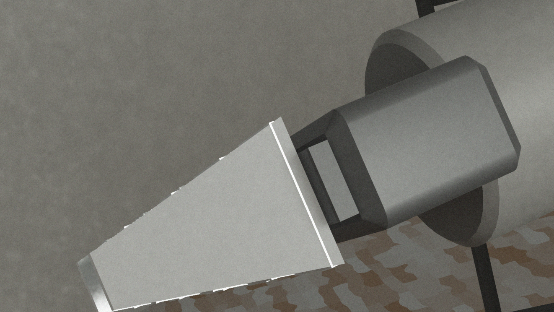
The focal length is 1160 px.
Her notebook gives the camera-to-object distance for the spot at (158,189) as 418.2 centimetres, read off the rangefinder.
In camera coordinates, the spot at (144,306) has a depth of 415.5 centimetres.
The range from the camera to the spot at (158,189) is 418.2 centimetres.
